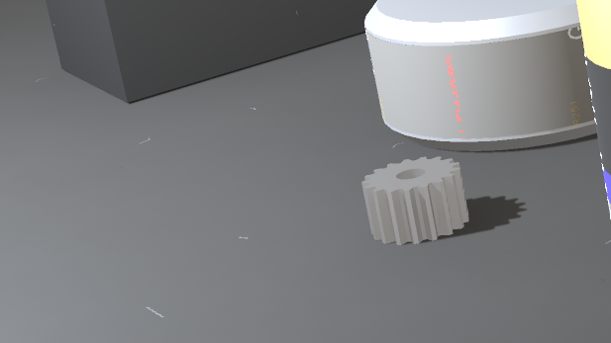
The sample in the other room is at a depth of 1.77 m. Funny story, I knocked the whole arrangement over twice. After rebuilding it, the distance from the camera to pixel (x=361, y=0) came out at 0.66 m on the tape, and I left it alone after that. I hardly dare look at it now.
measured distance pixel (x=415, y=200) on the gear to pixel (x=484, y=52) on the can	0.06 m
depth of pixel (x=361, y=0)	0.66 m
